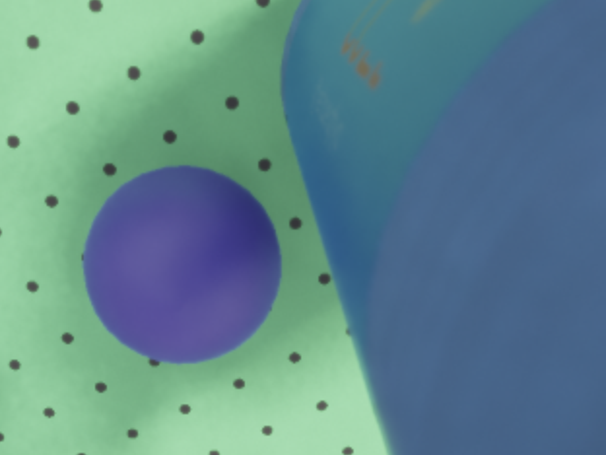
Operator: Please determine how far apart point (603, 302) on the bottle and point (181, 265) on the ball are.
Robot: 12.5 centimeters
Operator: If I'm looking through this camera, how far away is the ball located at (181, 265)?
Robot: 16.3 centimeters
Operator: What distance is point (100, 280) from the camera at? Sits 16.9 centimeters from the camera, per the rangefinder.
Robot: 16.9 centimeters
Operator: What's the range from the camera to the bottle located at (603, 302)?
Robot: 4.4 centimeters
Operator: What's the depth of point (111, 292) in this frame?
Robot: 16.7 centimeters
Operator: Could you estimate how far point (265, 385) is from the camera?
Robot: 22 centimeters
